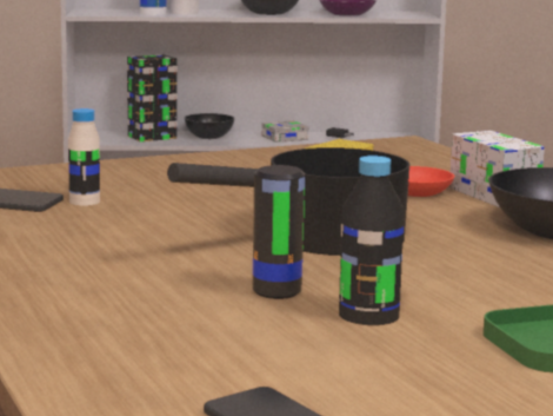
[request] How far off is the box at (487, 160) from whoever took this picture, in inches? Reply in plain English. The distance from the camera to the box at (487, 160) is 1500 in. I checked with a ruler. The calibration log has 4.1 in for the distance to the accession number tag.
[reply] About 65.8 in, going by the photo. Is 1500 in a typo?
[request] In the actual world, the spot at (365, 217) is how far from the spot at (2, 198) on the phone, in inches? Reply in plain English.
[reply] approx 25 in
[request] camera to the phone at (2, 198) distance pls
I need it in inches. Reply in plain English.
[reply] Roughly 63.5 in.
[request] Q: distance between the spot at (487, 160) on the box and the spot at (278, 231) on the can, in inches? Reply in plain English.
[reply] roughly 20.5 in
